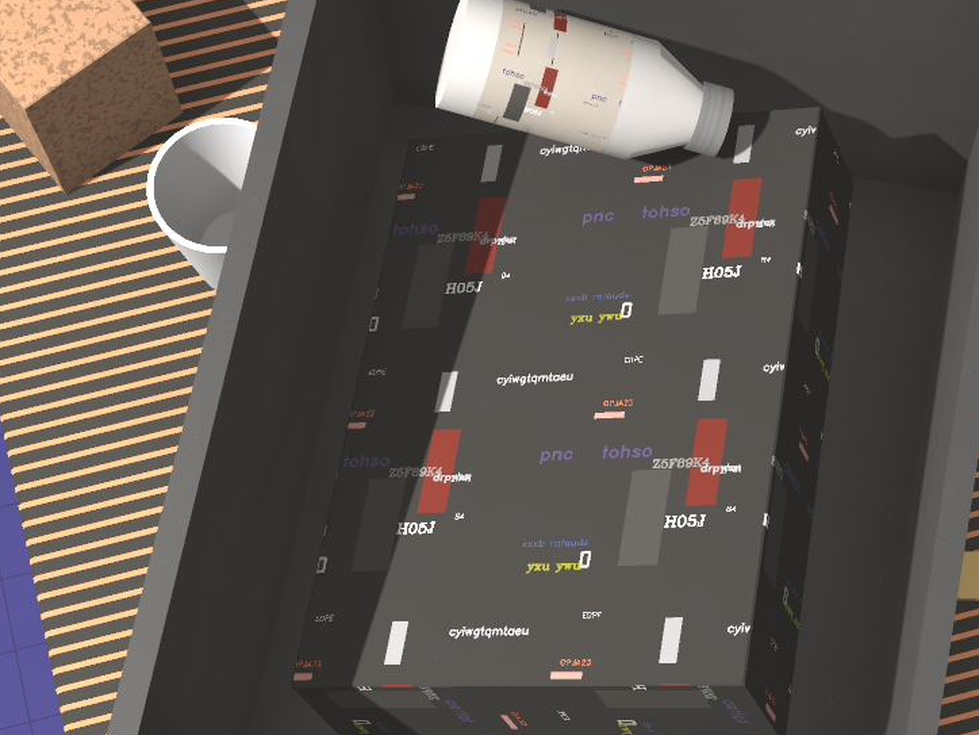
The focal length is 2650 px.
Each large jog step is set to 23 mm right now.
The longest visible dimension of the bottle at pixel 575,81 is 125 mm.
